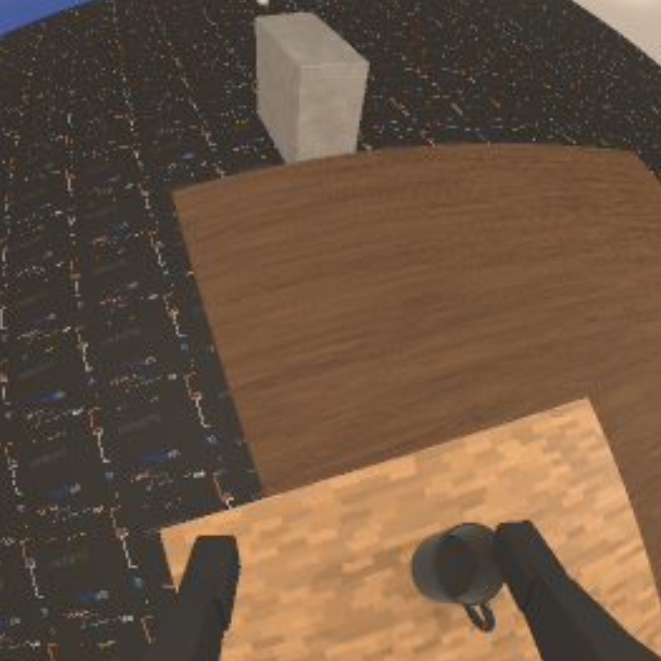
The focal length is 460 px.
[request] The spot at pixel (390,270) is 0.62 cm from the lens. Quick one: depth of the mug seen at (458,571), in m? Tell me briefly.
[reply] 0.422 m from the camera.
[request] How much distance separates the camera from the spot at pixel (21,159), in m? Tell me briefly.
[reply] Approximately 1.685 m.
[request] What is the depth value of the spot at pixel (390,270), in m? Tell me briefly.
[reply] About 0.623 m, going by the photo. Is 0.62 cm a typo?
